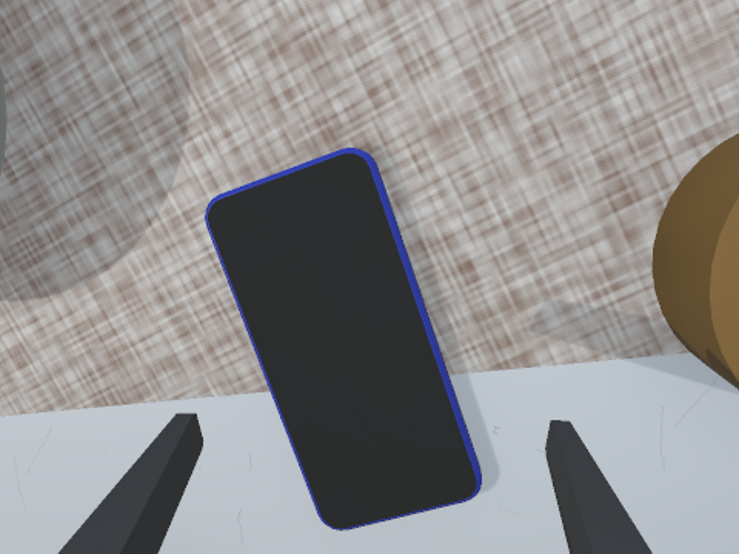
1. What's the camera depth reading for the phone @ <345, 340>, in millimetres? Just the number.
209
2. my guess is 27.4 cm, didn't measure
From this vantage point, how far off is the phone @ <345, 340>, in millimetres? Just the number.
209
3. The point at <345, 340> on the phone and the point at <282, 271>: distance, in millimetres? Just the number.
36
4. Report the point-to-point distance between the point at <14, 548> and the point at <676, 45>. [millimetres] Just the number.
353
